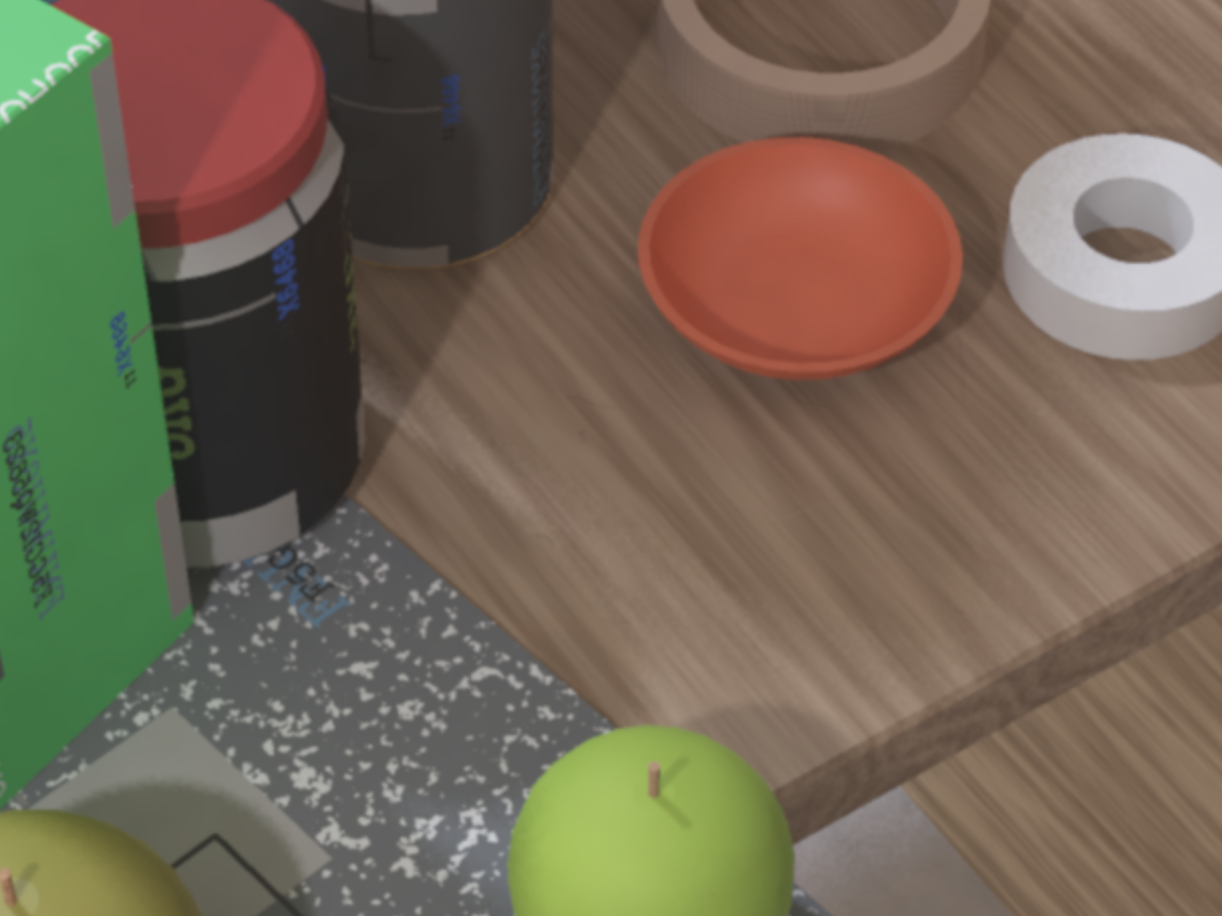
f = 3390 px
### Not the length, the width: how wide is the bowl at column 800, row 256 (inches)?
3

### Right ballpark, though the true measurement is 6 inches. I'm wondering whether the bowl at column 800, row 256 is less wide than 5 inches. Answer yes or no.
No.

